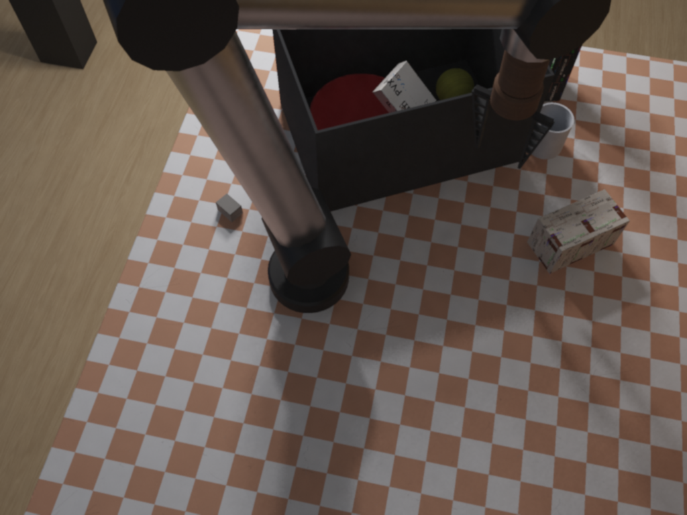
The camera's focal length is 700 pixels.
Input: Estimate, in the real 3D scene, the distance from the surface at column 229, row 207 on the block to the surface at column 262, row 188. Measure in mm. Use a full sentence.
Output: In the real scene, the surface at column 229, row 207 on the block and the surface at column 262, row 188 are separated by 375 millimetres, point to point.
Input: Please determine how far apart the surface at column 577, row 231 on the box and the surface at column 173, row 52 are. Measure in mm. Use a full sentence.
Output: The distance from the surface at column 577, row 231 on the box to the surface at column 173, row 52 is 742 millimetres.
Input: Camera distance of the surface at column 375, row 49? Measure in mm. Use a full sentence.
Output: The range from the camera to the surface at column 375, row 49 is 1275 millimetres.
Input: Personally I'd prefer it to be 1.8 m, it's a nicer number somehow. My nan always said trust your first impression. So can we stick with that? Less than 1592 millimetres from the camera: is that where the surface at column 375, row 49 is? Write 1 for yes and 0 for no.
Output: 1
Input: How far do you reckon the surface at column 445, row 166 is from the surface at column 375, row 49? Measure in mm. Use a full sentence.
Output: Measured in 3D, the distance from the surface at column 445, row 166 to the surface at column 375, row 49 is 262 millimetres.
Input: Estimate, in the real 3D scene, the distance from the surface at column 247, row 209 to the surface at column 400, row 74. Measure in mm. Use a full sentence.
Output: Measured point to point, the surface at column 247, row 209 and the surface at column 400, row 74 are 346 millimetres apart.
